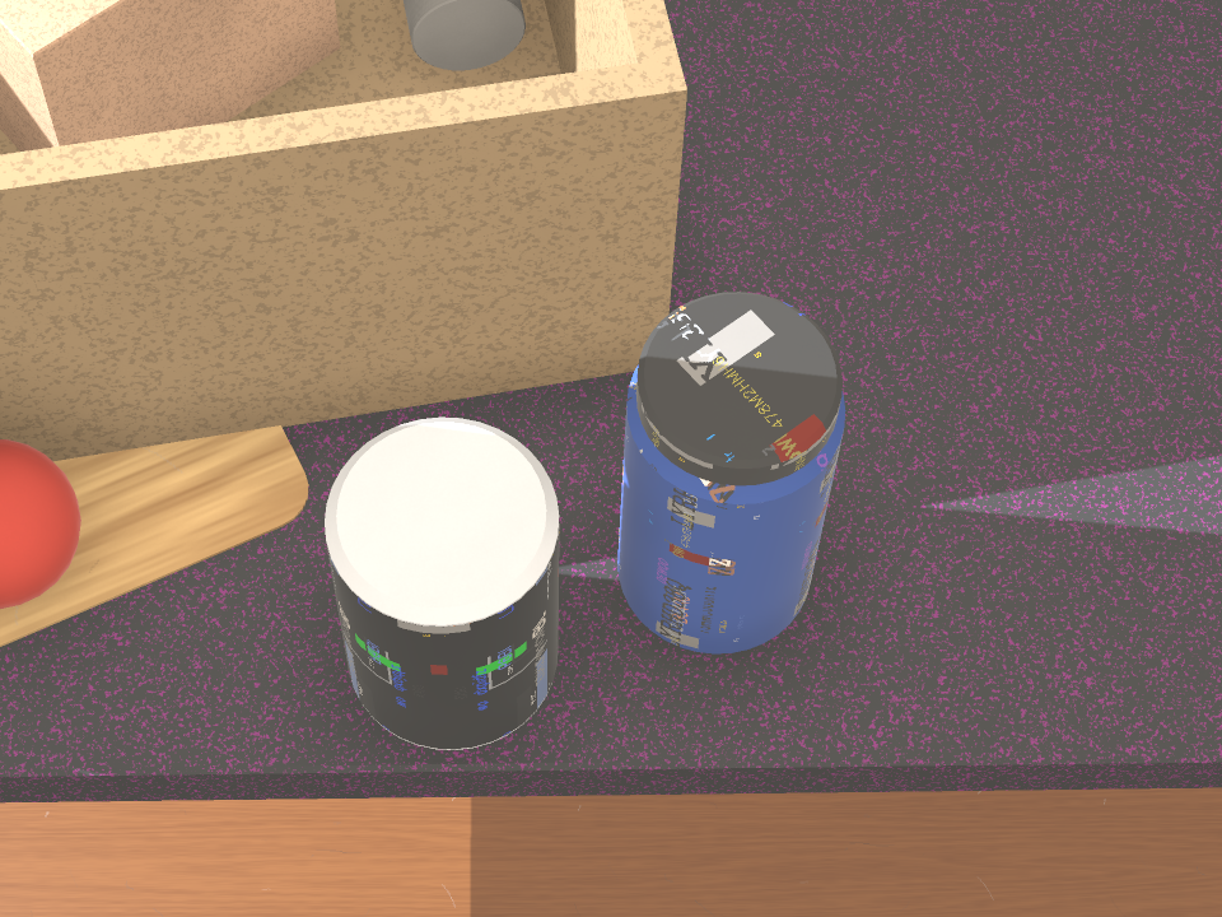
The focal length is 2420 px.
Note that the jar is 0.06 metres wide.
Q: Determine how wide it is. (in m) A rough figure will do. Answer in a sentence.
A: The true width of the jar is 0.06 metres.
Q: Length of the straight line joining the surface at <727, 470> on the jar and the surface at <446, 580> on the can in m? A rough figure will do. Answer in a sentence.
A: A straight line from the surface at <727, 470> on the jar to the surface at <446, 580> on the can would be 0.08 metres long.
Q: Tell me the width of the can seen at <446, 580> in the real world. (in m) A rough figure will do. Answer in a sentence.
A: Measured across, the can seen at <446, 580> comes to 0.06 metres.
